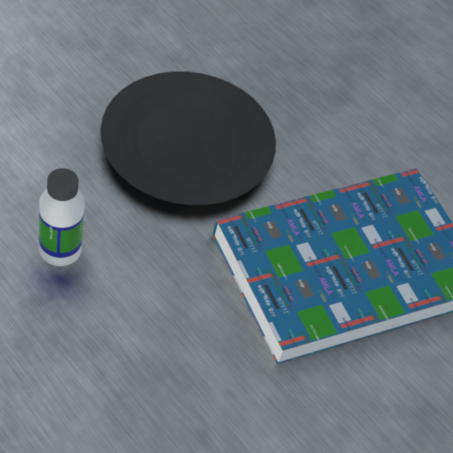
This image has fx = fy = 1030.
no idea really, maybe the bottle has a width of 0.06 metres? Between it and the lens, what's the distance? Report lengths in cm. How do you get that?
Actual span ≈ 4.3 cm
Endpoints: (39, 217), (83, 217)
Apparent span = 83 − 39 = 44 px
Depth = focal length × actual span ÷ apparent span = 1030 × 4.3 ÷ 44 = 100.7 cm
